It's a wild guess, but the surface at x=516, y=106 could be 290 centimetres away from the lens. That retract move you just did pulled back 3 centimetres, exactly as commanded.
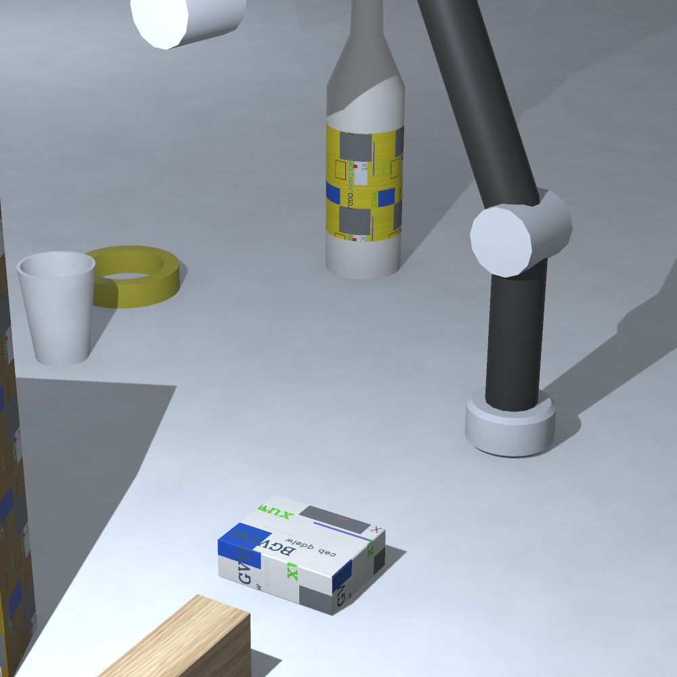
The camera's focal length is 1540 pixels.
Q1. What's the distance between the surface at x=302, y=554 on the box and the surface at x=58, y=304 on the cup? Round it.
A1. approximately 40 centimetres

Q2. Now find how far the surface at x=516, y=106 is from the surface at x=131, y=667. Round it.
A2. approximately 139 centimetres

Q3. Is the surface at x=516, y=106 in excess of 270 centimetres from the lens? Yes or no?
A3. no

